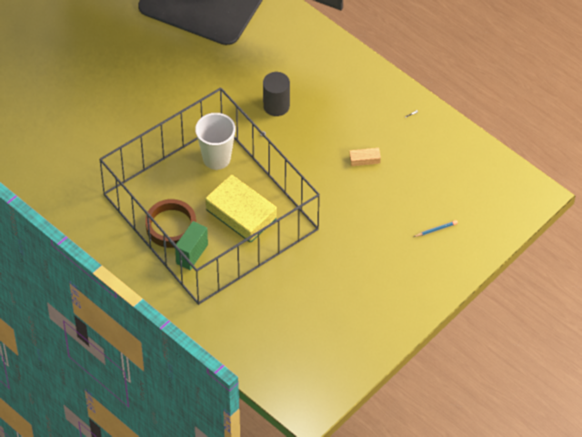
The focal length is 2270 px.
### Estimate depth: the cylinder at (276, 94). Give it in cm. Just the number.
432

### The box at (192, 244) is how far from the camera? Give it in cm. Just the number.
414

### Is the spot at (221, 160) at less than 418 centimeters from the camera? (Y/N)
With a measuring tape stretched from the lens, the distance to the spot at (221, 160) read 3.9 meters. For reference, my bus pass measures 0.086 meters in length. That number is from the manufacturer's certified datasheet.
Y

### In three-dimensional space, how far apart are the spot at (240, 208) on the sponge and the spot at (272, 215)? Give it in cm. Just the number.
6

